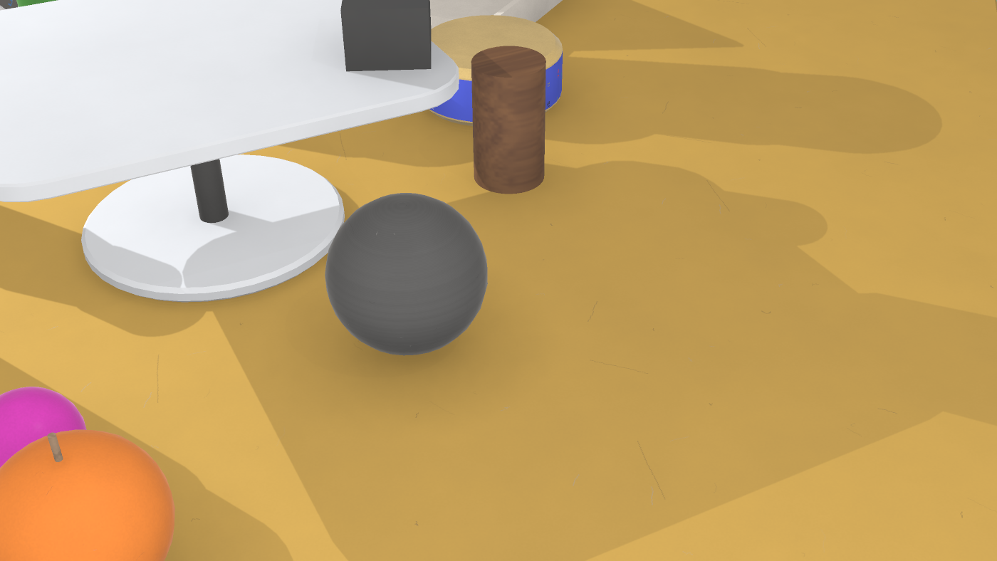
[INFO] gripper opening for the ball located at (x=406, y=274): 6.5 cm
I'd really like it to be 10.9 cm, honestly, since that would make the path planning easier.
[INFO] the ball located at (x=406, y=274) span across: 6.5 cm
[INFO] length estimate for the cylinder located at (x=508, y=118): 7.4 cm
